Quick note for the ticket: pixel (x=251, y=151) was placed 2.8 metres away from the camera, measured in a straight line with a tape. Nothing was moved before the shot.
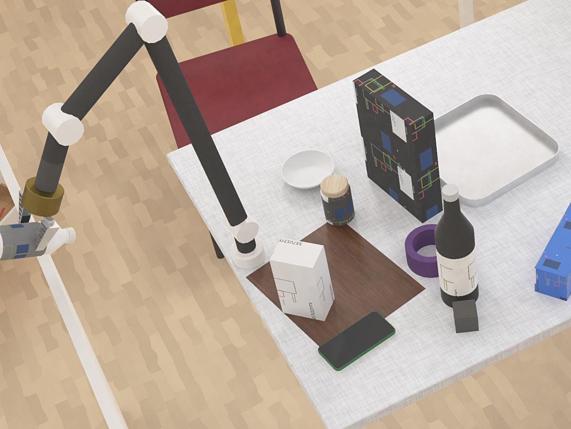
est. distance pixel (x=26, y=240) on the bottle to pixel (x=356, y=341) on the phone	0.67 metres.
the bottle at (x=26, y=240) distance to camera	2.16 metres.
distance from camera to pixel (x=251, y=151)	2.8 metres.
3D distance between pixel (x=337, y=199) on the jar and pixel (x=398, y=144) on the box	0.18 metres.
